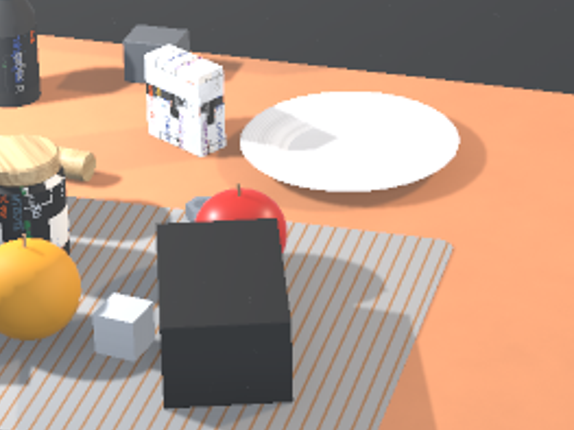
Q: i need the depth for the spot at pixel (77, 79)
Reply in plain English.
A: The camera is 2.1 metres from the spot at pixel (77, 79).
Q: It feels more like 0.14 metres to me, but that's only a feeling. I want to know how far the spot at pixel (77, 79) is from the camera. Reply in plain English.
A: About 2.1 metres.
